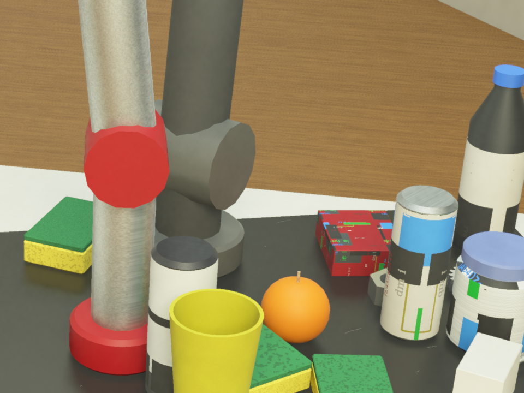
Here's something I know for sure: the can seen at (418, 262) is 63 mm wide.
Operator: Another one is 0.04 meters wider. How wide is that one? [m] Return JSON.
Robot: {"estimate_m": 0.103}
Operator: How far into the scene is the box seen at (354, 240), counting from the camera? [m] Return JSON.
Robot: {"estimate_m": 1.506}
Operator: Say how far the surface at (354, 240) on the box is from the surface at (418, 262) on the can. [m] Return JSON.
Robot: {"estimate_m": 0.183}
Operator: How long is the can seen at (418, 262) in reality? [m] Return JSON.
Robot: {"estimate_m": 0.168}
